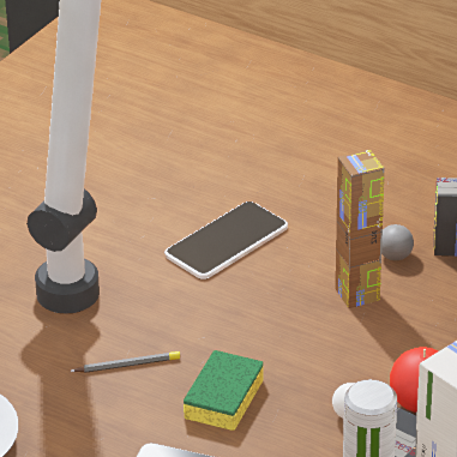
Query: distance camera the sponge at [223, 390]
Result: 2.39 m
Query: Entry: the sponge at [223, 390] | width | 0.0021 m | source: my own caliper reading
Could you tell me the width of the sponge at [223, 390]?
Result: About 0.06 m, going by the photo. Is 0.0021 m a typo?
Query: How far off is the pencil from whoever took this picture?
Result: 2.46 m
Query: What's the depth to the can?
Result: 2.24 m
